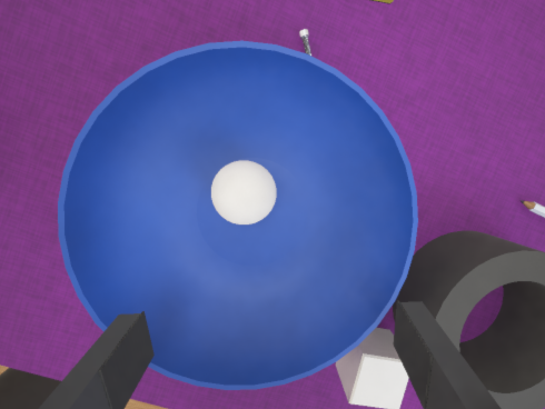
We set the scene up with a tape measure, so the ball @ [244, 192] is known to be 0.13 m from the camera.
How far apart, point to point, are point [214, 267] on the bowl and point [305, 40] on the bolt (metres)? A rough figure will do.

It comes to 0.15 m.

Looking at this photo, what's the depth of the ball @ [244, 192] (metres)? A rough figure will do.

0.13 m.

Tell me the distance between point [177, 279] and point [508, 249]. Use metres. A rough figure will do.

Straight line: 0.19 m.

